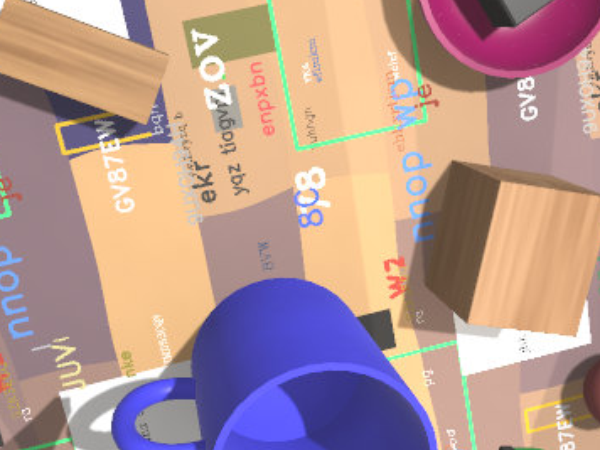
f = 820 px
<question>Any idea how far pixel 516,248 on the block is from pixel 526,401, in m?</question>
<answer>0.121m</answer>
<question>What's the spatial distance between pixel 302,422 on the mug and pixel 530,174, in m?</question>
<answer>0.164m</answer>
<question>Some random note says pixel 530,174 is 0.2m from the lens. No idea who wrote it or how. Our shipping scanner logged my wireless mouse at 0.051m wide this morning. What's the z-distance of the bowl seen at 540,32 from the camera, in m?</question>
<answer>0.382m</answer>
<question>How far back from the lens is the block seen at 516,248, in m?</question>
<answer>0.355m</answer>
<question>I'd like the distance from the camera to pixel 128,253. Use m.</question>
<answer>0.379m</answer>
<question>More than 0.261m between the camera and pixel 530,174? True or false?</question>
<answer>true</answer>
